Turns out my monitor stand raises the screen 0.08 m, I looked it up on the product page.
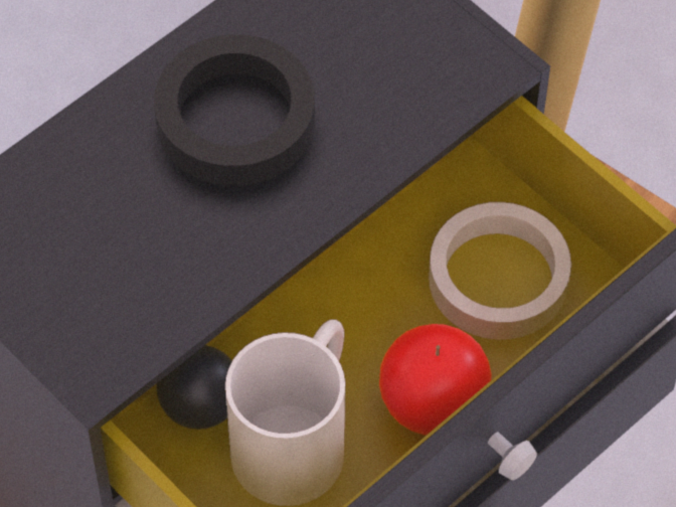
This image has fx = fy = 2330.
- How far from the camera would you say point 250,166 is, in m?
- 1.53 m.
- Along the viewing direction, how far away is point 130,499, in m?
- 1.54 m.
